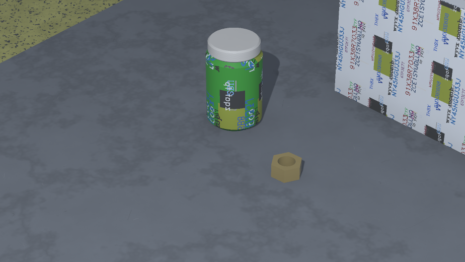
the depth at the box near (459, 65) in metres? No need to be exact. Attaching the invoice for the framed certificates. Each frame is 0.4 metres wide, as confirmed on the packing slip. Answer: 1.19 metres from the camera.
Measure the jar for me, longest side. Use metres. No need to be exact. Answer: It's about 0.12 metres long.
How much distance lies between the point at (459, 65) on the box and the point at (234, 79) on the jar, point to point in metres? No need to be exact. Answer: Around 0.26 metres.
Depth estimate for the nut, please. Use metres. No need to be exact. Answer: Around 1.17 metres.
